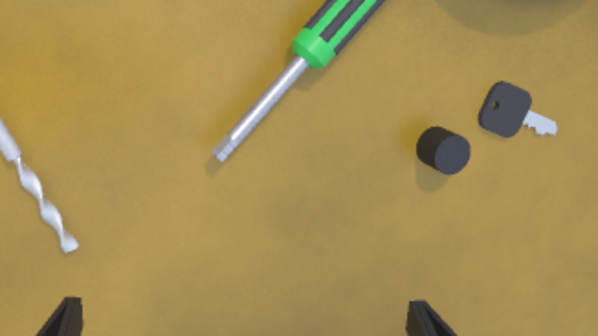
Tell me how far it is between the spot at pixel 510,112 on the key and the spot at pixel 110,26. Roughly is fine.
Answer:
19 cm
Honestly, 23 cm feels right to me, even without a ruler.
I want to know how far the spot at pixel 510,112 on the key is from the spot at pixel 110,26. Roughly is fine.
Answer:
19 cm
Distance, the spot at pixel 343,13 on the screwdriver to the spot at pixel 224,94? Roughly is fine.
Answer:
6 cm
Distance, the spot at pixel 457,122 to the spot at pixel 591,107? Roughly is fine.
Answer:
8 cm
